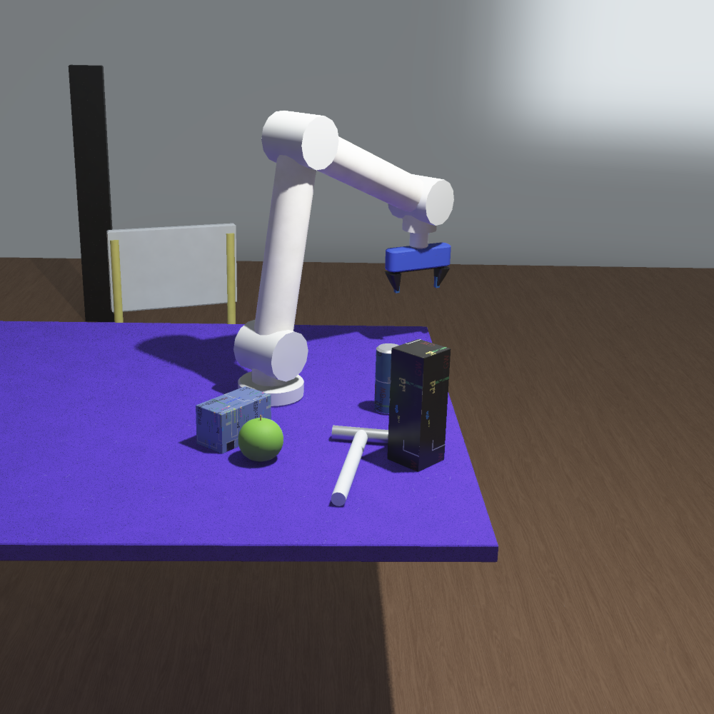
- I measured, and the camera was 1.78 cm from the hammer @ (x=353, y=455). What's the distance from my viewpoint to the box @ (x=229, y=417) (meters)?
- around 1.82 meters
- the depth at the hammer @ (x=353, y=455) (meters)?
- 1.78 cm can't be right. It looks like about 1.78 meters.
